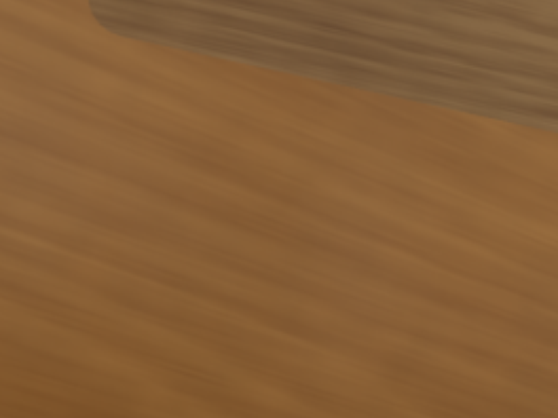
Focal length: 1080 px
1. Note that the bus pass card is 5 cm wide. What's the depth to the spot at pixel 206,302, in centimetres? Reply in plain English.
It's roughly 46 cm from the lens.
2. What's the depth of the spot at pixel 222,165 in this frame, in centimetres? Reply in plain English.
It's 44 cm away.
